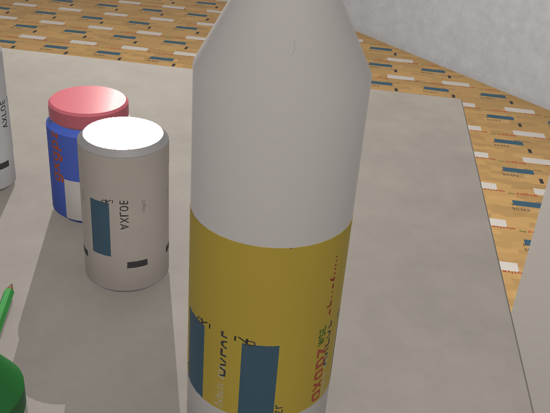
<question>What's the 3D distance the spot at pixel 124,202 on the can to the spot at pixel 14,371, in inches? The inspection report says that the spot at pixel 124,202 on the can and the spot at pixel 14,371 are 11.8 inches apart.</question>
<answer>From what you told me, 11.8 inches.</answer>
